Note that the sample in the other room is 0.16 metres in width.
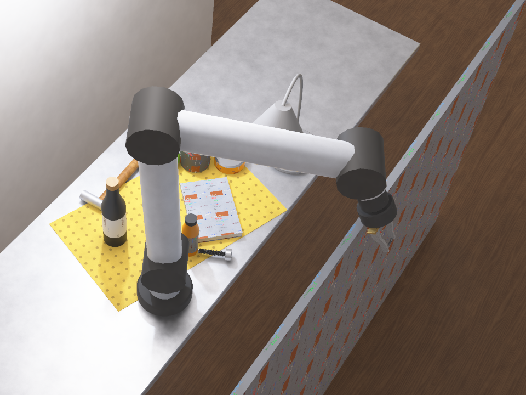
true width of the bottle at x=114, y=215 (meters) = 0.06
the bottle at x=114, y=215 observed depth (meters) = 2.25
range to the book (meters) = 2.43
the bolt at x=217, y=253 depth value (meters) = 2.35
